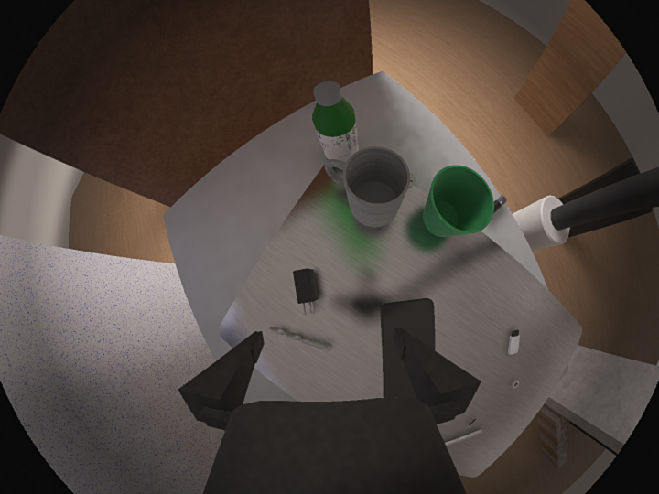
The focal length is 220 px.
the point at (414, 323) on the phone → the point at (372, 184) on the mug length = 0.21 meters.
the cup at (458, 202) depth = 0.277 meters.
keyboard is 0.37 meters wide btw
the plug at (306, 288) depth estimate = 0.28 meters.
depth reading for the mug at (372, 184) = 0.318 meters.
